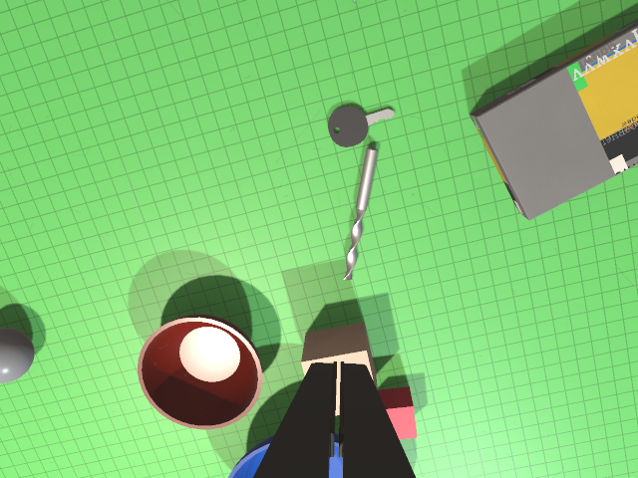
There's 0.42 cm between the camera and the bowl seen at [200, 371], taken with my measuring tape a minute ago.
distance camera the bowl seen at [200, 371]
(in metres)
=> 0.42 cm can't be right. It looks like about 0.417 meters.
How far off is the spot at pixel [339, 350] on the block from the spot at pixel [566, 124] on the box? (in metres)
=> about 0.202 meters
